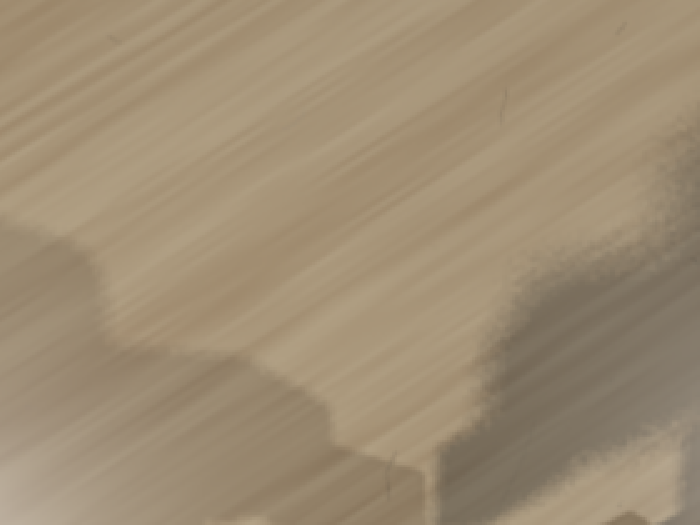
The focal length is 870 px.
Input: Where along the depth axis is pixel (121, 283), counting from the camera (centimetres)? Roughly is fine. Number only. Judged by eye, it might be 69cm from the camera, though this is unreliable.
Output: 16
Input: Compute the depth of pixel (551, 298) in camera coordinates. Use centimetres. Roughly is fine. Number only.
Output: 15
